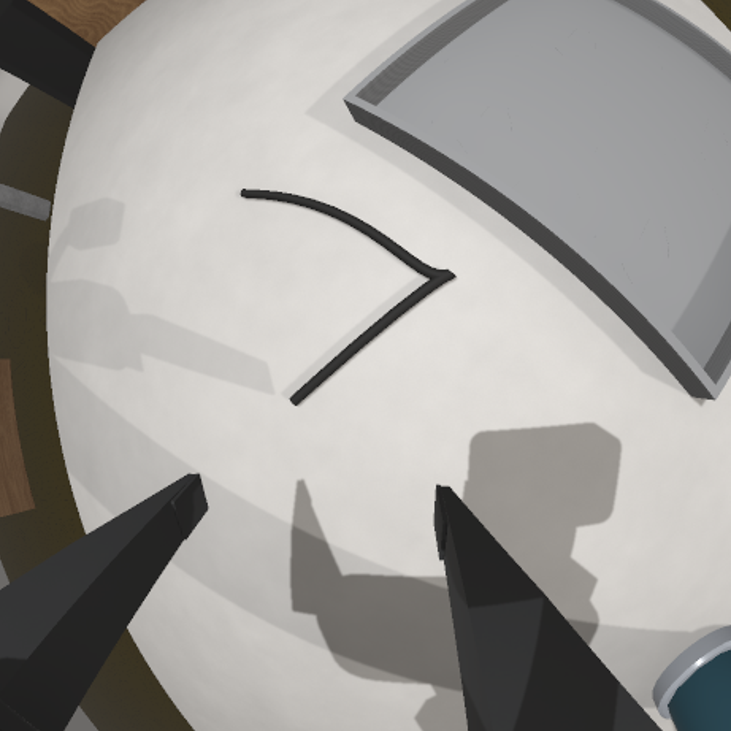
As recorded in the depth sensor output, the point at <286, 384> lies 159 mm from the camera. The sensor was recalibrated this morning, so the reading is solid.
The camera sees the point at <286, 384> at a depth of 159 mm.
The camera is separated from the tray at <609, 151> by 115 mm.
